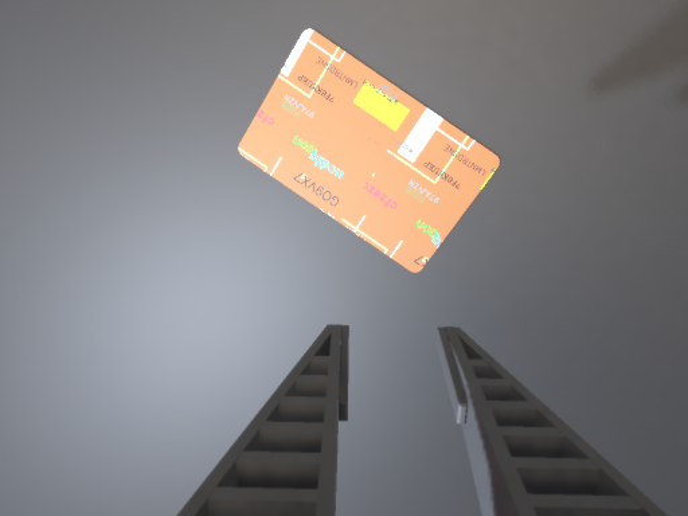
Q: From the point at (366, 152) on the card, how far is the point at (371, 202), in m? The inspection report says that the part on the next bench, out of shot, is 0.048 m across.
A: 0.019 m
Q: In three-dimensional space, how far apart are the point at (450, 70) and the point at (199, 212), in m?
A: 0.112 m
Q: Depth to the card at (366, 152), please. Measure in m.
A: 0.216 m
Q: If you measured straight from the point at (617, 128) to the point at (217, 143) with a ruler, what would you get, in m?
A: 0.147 m
